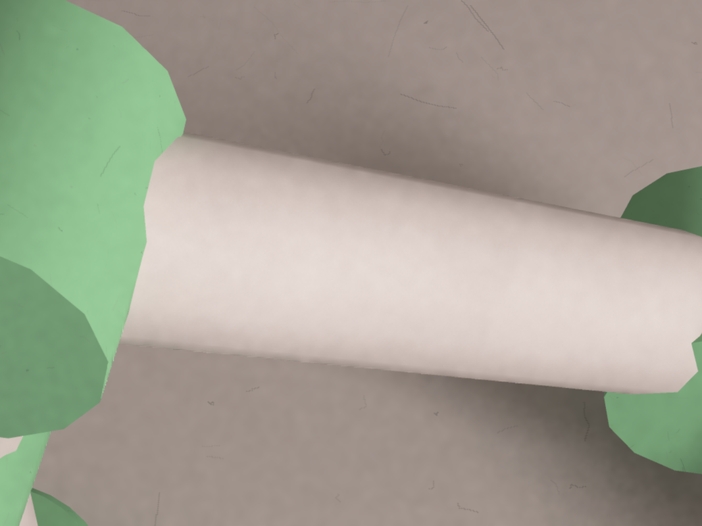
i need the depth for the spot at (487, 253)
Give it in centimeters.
60 centimeters.
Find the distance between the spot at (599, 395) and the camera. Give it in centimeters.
82 centimeters.
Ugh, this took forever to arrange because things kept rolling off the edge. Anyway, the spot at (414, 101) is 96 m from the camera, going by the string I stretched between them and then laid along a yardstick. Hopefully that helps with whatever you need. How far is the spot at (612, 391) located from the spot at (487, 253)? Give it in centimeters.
13 centimeters.
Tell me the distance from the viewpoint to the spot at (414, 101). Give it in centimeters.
96 m can't be right. It looks like about 96 centimeters.
